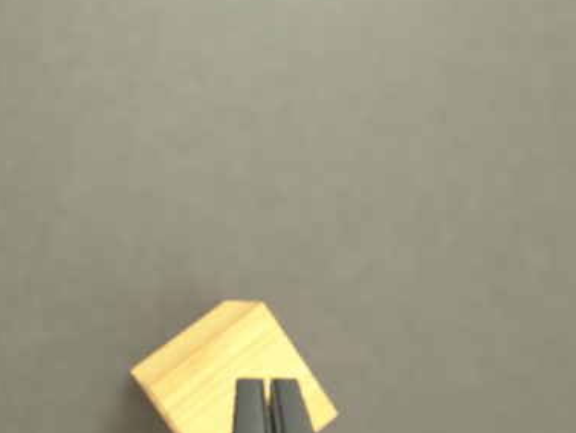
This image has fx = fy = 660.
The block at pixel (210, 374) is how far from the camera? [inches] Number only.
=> 5
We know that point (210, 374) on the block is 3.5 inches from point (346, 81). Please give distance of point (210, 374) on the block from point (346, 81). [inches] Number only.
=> 3.5
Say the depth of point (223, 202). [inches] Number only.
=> 6.4
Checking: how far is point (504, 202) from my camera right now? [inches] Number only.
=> 7.5
